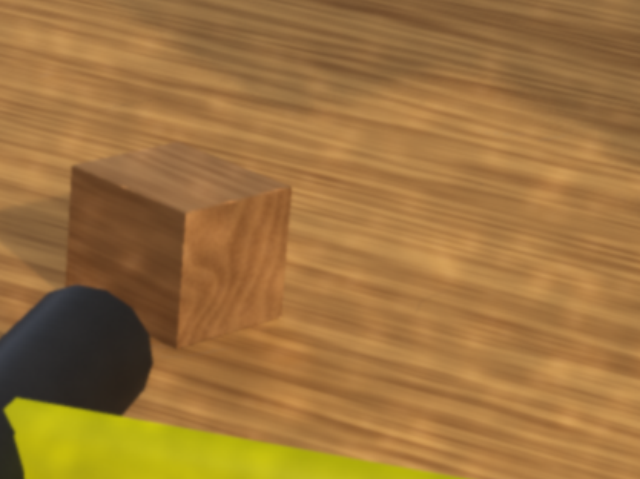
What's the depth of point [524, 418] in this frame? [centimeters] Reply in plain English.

Relative to the camera, point [524, 418] sits at a depth of 49.5 cm.

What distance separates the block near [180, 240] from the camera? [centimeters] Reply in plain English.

In camera coordinates, the block near [180, 240] has a depth of 50.7 cm.

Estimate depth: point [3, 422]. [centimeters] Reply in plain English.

Seen from the camera, point [3, 422] lies at a depth of 41.5 cm.

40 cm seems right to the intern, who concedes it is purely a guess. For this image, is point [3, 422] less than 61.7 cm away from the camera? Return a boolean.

True

